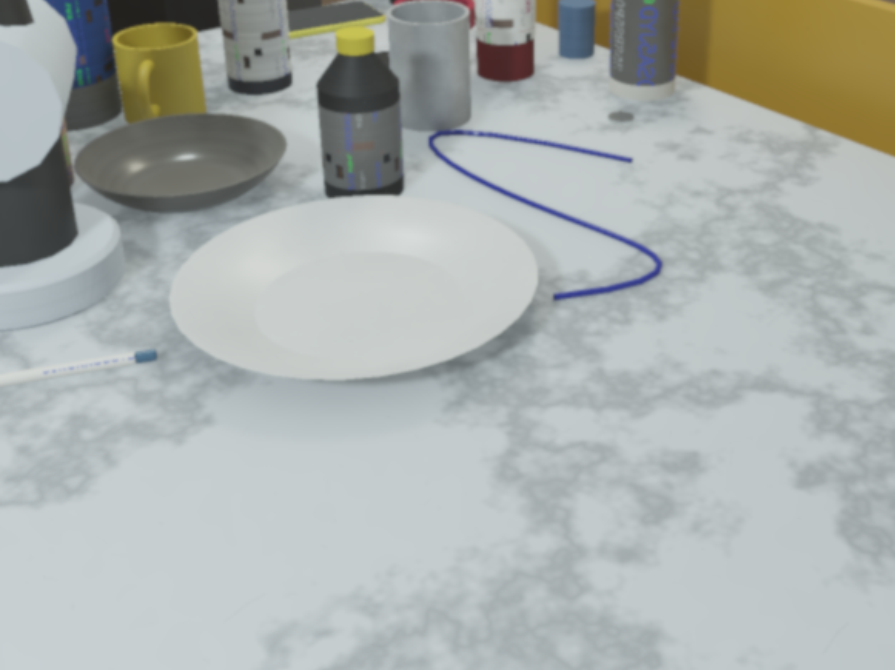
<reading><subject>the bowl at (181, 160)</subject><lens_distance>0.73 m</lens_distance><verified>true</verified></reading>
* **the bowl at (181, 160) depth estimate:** 0.73 m.
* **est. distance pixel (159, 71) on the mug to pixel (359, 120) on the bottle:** 0.18 m.
